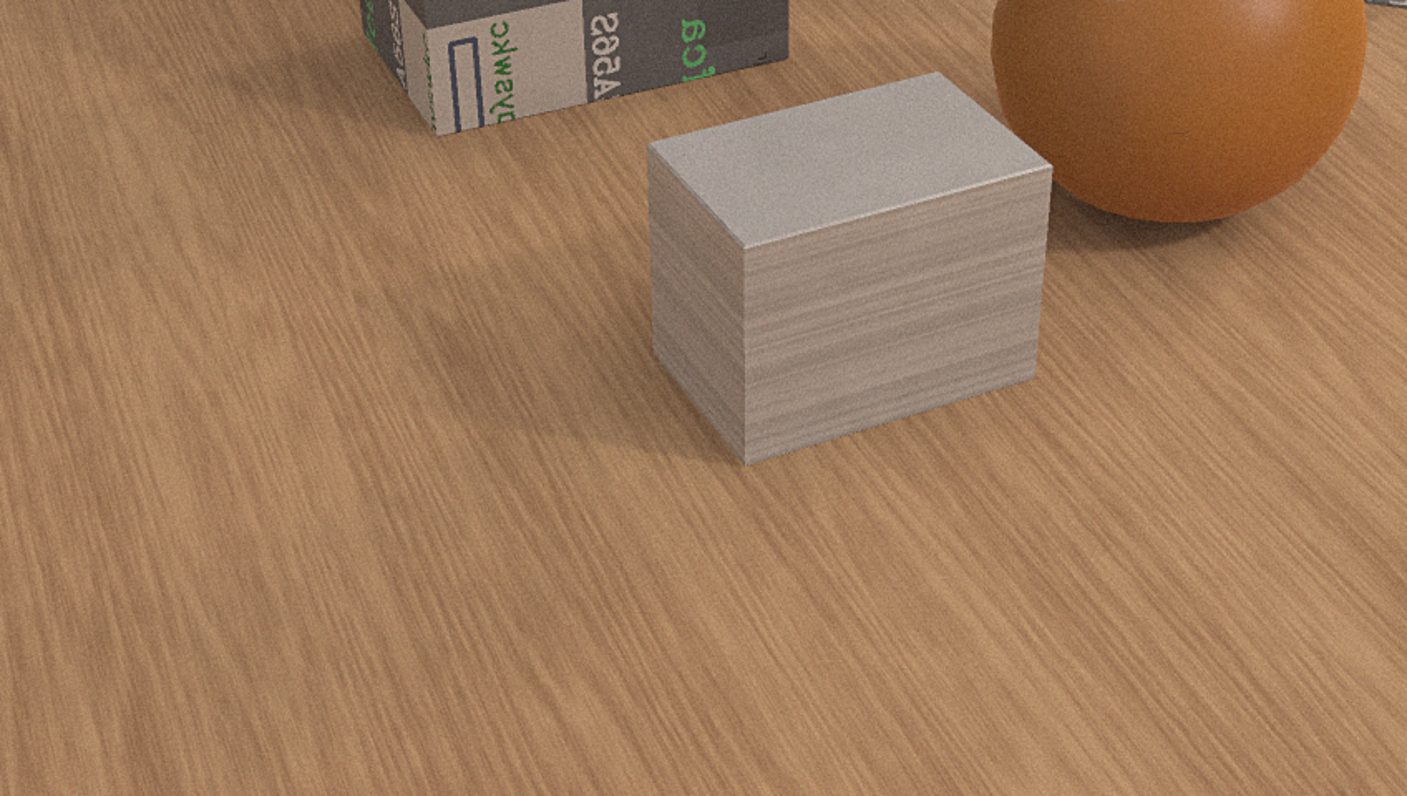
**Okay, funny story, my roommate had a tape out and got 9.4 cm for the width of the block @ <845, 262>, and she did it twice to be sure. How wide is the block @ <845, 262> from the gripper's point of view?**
9.4 cm

